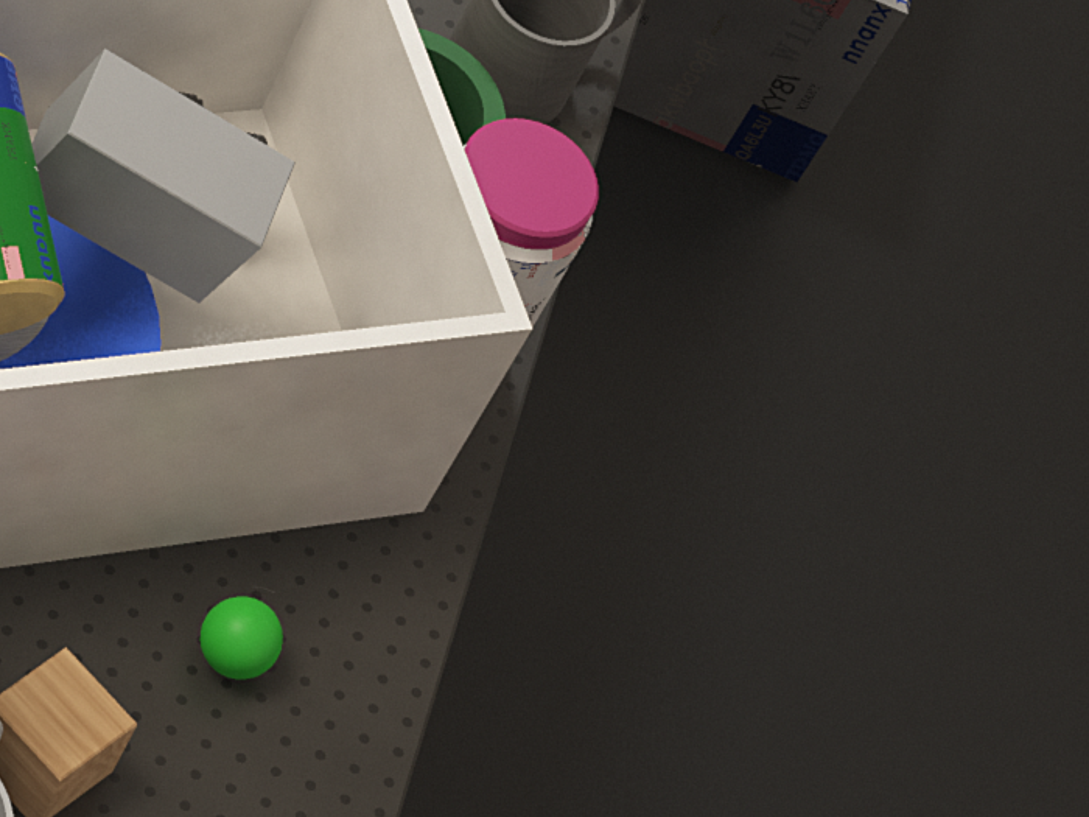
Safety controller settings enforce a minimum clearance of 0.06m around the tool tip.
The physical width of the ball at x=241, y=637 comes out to 0.04m.
